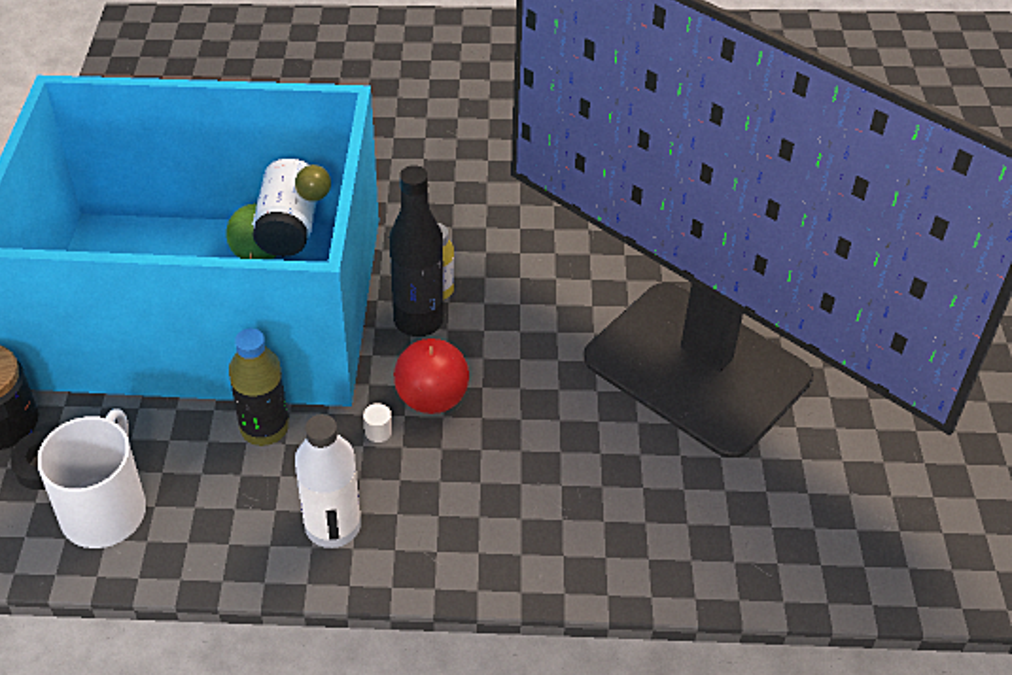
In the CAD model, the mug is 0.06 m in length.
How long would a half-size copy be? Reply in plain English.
That comes to 0.03 m.
